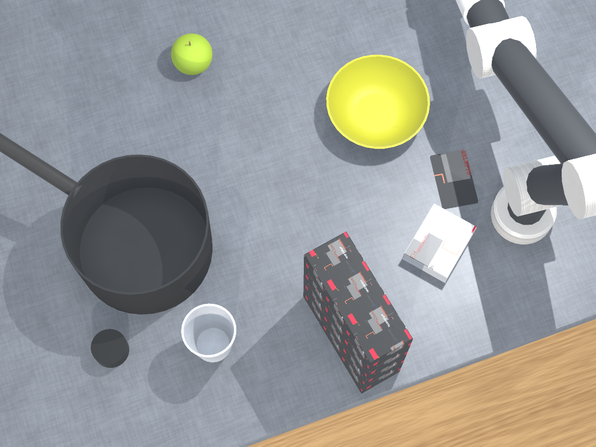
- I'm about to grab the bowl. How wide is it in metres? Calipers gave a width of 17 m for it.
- It looks closer to 0.15 m, so I'd double-check that 17 m.
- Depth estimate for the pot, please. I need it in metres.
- That's 1.64 m.
